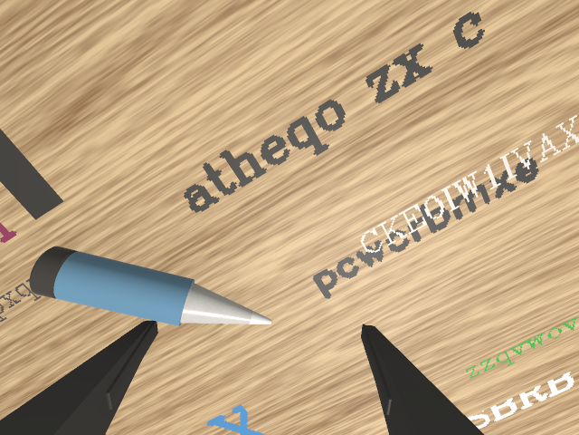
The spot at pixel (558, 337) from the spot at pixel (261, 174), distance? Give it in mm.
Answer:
162 millimeters
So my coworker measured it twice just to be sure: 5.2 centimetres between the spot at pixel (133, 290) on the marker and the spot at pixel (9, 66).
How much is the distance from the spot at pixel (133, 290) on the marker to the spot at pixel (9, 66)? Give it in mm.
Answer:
52 millimeters
